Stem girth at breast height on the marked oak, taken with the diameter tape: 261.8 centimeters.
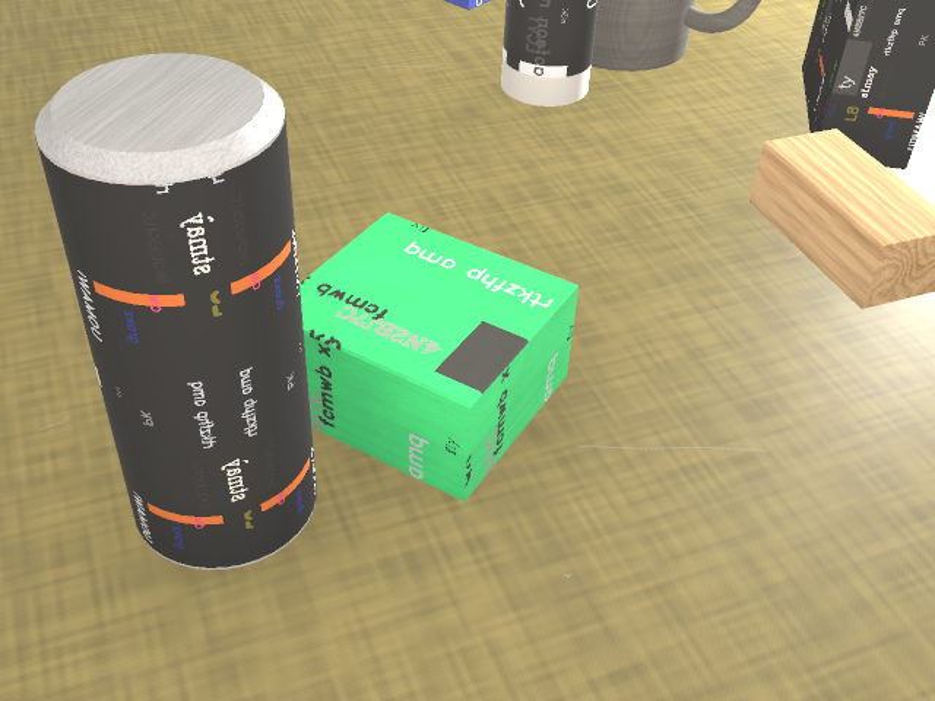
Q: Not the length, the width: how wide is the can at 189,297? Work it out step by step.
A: Distance: about 25.3 cm
Edges: (88, 336), (299, 281)
Size in pixels = sqrt((299 - 88)^2 + (336 - 281)^2) = 218 px
Focal length: about 1060 px
Physical size = distance * size in pixels / focal length = 25.3 * 218 / 1060 = 5.2 cm
